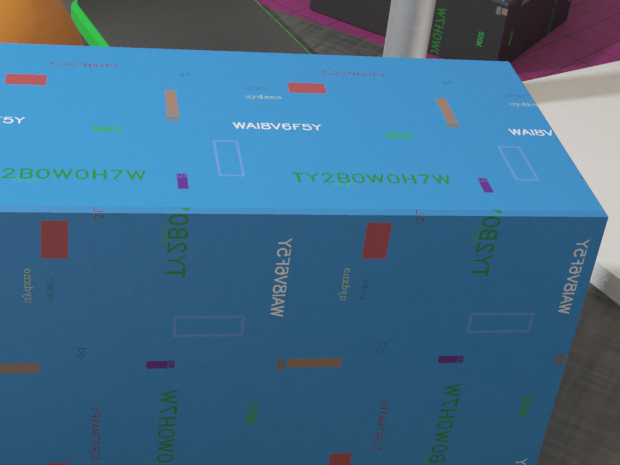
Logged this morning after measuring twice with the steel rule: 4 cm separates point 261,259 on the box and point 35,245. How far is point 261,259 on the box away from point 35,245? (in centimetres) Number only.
4
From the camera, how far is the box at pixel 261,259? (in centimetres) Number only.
21.9
